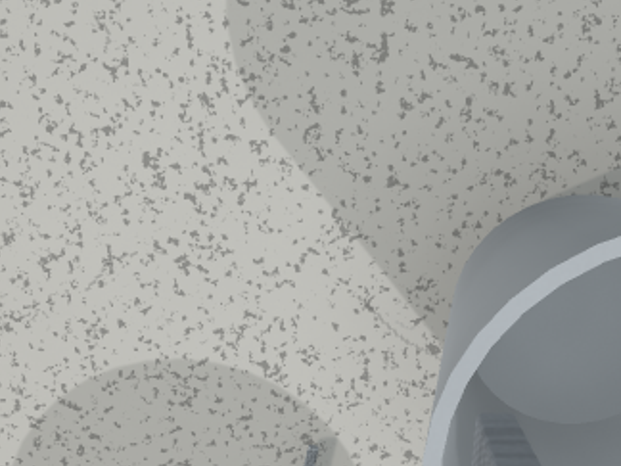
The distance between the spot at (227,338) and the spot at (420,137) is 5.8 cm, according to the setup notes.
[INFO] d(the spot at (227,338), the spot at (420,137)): 5.8 cm
